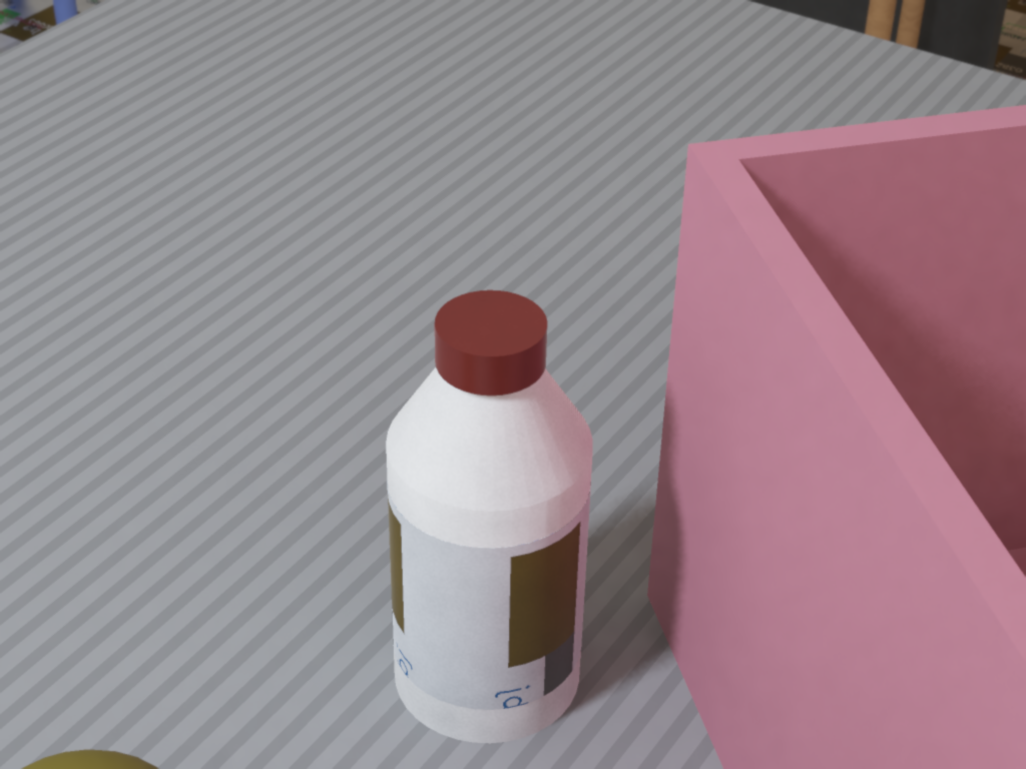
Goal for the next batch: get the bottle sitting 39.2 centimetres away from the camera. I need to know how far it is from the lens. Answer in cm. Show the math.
Actual span ≈ 5.6 cm
Opposite edges: (389, 516), (588, 516)
Apparent span = 588 - 389 = 199 px
Focal length ≈ 1730 px
Distance = focal length · actual span / apparent span = 1730 · 5.6 / 199 = 48.7 cm
